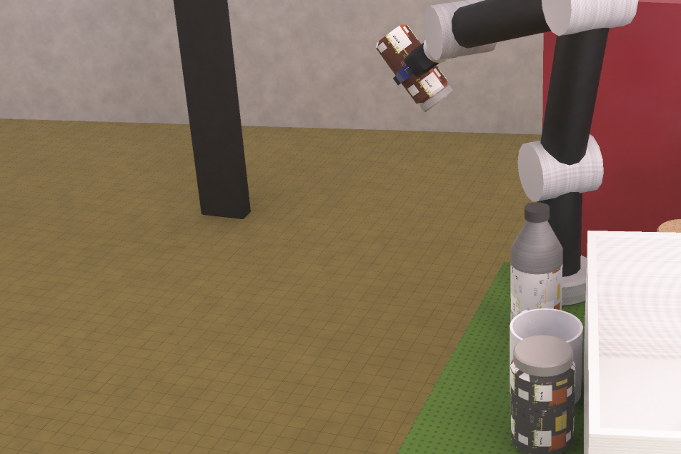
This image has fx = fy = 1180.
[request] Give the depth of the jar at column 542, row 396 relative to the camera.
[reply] The camera sees the jar at column 542, row 396 at a depth of 1.22m.
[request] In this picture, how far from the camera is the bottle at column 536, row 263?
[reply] The bottle at column 536, row 263 has a depth from the camera of 1.4m.
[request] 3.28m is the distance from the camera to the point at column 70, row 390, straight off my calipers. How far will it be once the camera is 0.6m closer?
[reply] That would be 2.68m.
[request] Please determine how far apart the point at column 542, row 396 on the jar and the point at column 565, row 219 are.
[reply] From the point at column 542, row 396 on the jar to the point at column 565, row 219 it is 0.39m.
